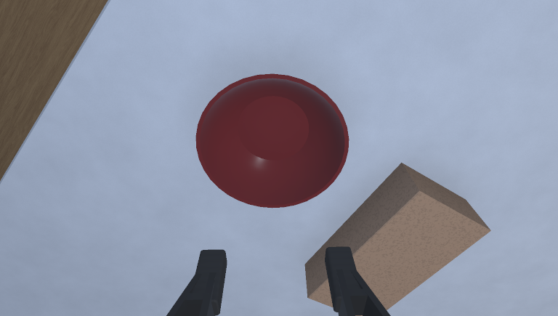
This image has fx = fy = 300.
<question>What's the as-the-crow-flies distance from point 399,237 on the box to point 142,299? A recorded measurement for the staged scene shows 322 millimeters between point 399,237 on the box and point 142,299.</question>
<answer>322 millimeters</answer>
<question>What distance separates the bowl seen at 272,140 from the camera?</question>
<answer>261 millimeters</answer>
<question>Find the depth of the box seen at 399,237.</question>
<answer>265 millimeters</answer>
